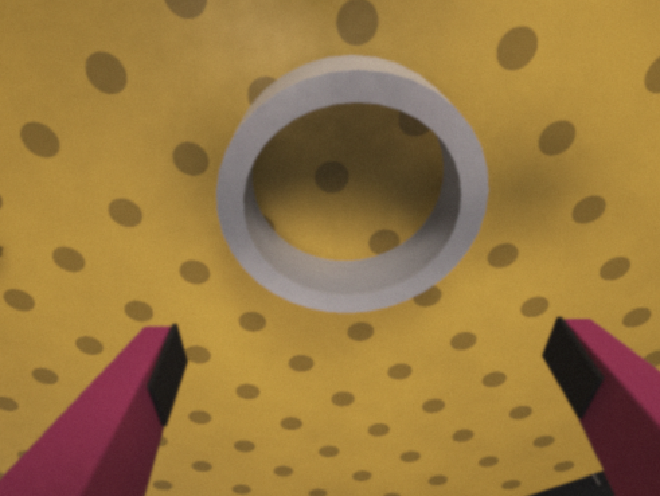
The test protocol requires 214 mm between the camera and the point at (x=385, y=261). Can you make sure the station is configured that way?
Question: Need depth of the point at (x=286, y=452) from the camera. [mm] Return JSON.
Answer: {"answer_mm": 272}

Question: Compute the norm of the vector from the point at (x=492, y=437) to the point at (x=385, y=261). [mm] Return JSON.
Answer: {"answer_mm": 165}

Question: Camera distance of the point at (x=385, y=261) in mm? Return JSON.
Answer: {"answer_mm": 181}

